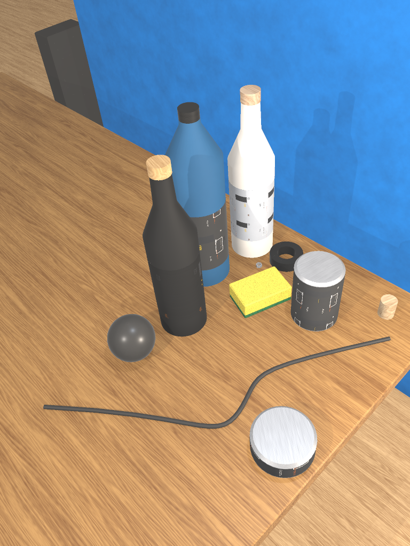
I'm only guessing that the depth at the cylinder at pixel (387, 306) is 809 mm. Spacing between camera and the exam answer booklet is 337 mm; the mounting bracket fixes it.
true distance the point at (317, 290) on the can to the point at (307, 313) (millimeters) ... 56
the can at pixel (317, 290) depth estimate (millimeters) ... 723
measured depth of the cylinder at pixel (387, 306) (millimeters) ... 779
